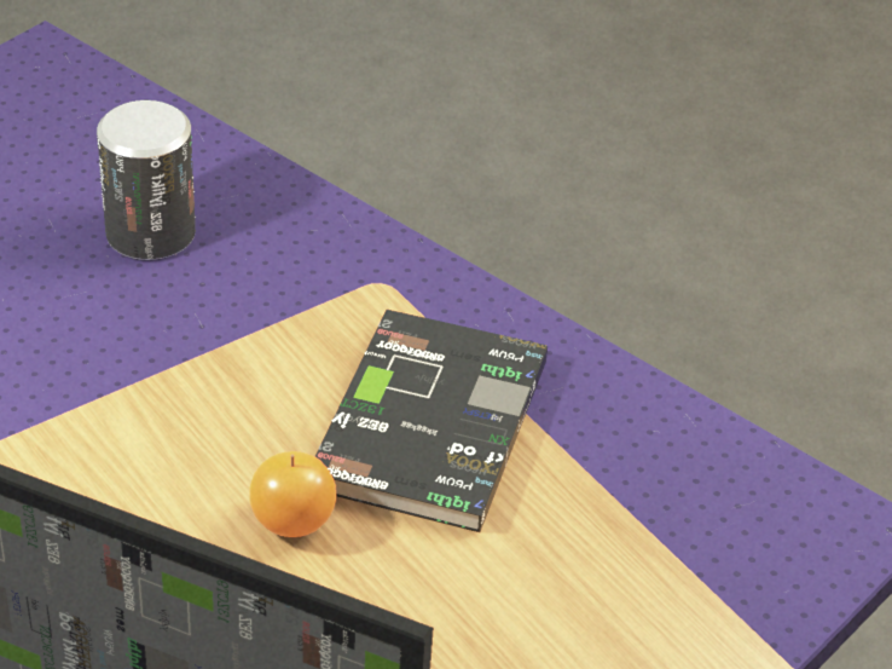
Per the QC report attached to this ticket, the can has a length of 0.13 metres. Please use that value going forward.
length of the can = 0.13 metres
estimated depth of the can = 1.57 metres
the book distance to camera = 1.47 metres
